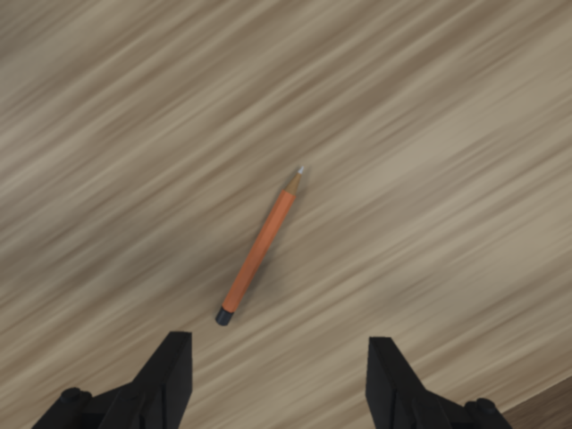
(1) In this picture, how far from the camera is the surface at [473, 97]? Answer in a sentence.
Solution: Its depth is about 21.2 cm.
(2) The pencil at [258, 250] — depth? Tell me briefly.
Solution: Roughly 21.9 cm.
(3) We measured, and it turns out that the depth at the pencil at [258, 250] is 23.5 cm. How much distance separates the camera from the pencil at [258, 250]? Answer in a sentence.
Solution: I'll go with the given 23.5 cm.
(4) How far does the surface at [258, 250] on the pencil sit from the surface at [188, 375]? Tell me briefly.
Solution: Straight line: 9.6 cm.
